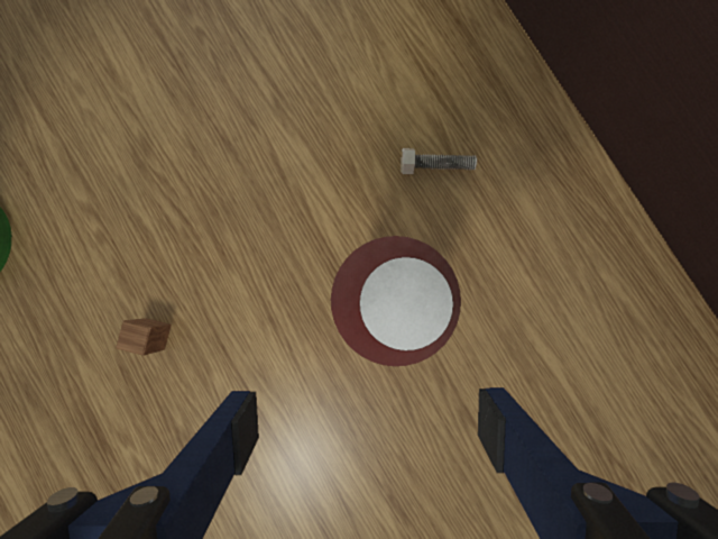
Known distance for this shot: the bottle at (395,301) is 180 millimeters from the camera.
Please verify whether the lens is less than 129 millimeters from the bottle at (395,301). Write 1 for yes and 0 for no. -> 0
